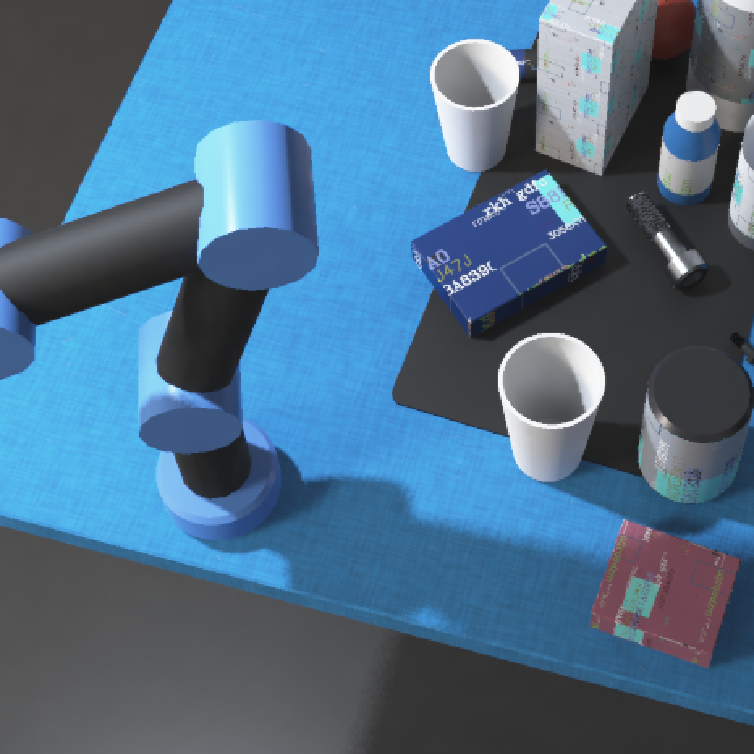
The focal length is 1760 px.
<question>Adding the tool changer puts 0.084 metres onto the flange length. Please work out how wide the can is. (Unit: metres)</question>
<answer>0.072 metres</answer>
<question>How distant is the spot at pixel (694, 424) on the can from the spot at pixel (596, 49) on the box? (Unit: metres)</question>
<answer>0.294 metres</answer>
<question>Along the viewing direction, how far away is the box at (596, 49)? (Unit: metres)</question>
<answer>1.307 metres</answer>
